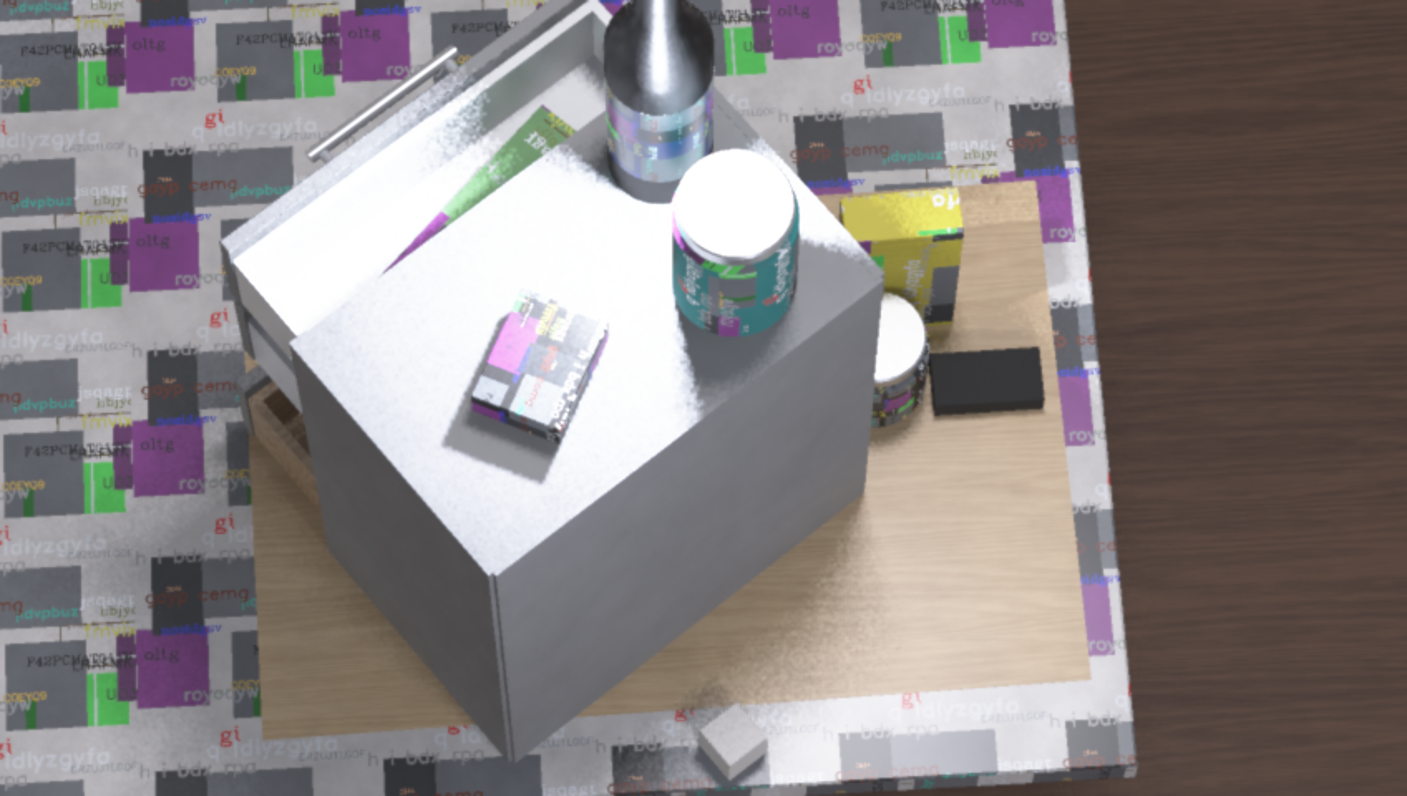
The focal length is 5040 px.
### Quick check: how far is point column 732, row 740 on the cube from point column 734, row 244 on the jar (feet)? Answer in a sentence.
The vector from point column 732, row 740 on the cube to point column 734, row 244 on the jar has a length of 1.8 ft.

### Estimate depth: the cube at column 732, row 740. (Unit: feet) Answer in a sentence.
The depth of the cube at column 732, row 740 is 12.7 ft.

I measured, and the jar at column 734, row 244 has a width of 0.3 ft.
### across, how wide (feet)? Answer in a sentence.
In reality, the jar at column 734, row 244 is 0.3 ft wide.

